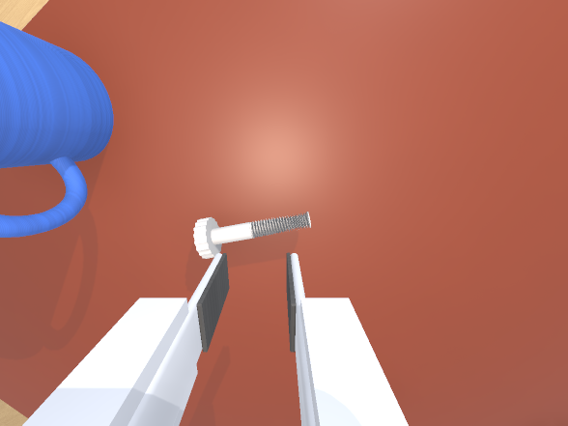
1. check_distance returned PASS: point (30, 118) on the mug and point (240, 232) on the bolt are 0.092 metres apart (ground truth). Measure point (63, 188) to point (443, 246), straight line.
~0.234 metres
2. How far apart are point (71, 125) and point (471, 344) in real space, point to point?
~0.274 metres
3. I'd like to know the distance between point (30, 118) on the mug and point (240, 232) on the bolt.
0.092 metres
